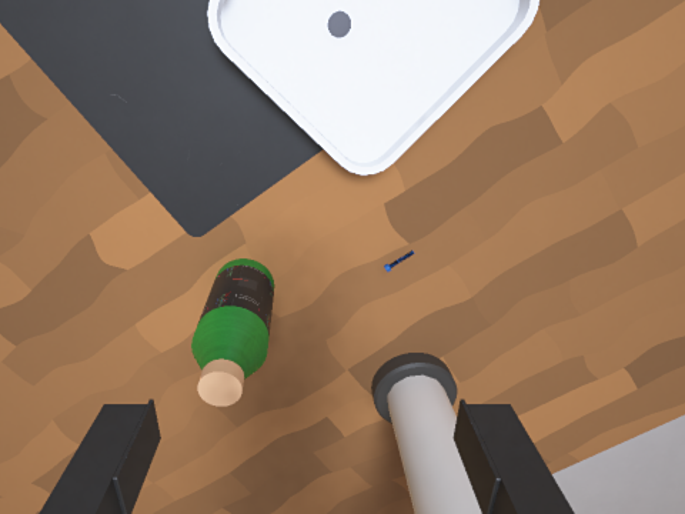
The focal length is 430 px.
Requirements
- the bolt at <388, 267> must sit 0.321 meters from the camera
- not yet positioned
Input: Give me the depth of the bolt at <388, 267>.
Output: 0.418 meters.
